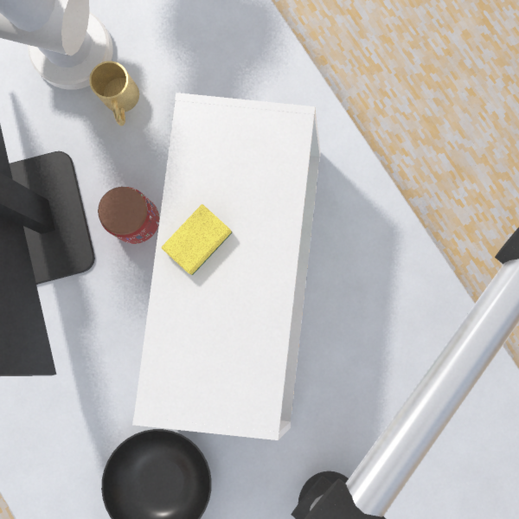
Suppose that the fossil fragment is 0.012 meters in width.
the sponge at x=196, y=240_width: 0.06 meters
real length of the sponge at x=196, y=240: 0.08 meters
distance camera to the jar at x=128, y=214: 1.47 meters
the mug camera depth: 1.6 meters
